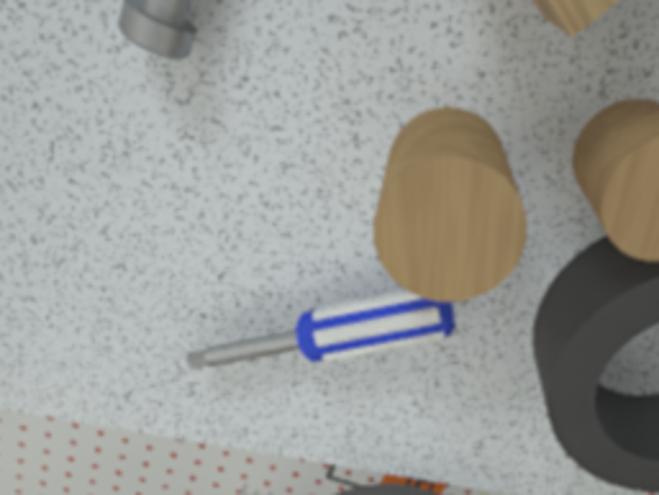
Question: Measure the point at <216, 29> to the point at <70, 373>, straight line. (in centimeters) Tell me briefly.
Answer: approx 19.1 cm

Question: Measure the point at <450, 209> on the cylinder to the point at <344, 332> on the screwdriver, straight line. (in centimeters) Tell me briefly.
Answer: 9.6 cm or so.

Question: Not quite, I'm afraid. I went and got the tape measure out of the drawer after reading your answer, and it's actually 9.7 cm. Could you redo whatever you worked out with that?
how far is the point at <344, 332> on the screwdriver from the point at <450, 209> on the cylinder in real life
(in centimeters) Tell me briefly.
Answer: 9.7 cm

